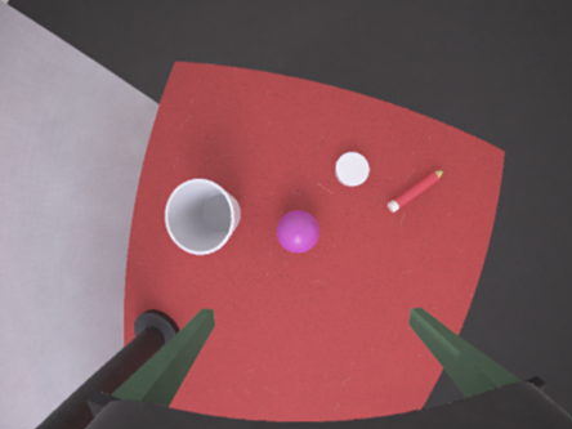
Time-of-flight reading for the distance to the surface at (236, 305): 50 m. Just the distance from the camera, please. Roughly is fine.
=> Roughly 0.4 m. The 50 m figure must have the wrong number or unit.
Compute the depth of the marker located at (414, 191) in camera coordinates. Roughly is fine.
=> 0.37 m.
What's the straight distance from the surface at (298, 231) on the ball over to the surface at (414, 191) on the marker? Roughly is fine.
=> 0.18 m.
